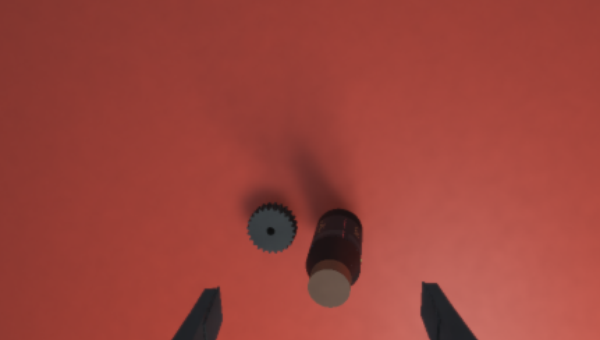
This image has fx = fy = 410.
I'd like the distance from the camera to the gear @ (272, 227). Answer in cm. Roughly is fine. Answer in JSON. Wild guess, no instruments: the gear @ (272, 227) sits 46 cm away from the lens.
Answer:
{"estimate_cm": 38}
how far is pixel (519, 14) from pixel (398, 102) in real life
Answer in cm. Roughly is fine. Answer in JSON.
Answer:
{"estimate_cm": 11}
